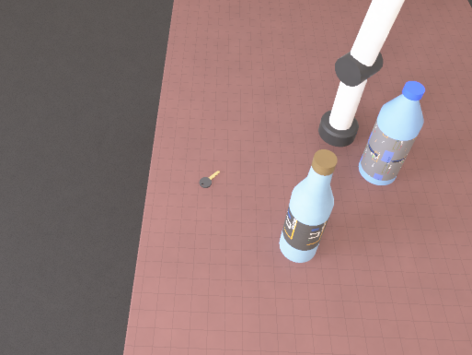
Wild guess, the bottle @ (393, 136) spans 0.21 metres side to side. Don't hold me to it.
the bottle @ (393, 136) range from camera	0.804 metres
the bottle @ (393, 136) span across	0.066 metres
